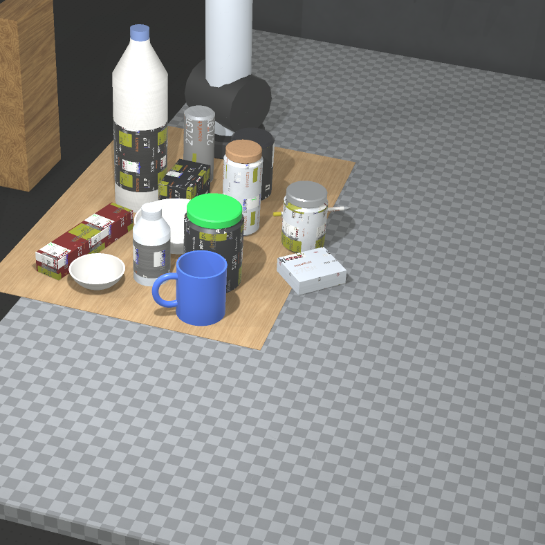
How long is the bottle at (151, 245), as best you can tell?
0.13 meters.
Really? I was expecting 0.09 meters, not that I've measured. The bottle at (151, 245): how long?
0.13 meters.
